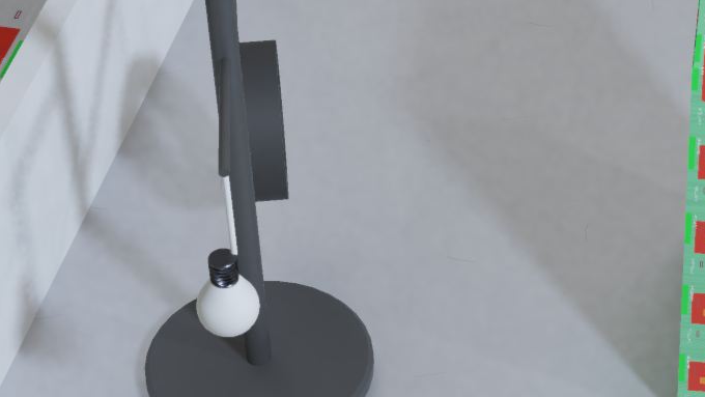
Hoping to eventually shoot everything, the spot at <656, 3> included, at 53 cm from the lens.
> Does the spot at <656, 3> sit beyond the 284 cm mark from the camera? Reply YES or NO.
NO.
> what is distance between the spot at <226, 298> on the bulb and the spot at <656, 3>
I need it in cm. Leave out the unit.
61
